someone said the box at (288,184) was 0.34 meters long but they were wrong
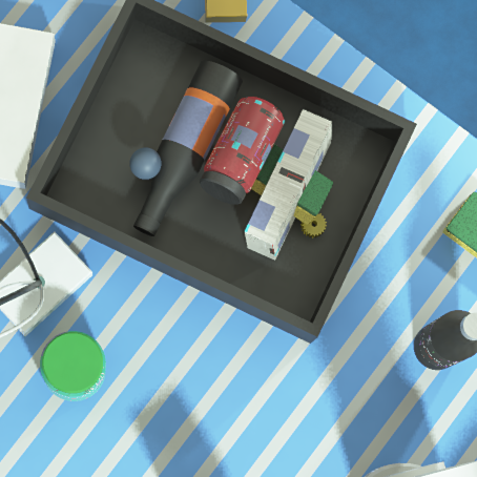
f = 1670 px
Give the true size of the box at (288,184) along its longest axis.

0.19 meters

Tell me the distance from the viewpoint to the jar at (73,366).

2.01 meters

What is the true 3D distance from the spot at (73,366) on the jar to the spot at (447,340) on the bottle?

0.45 meters

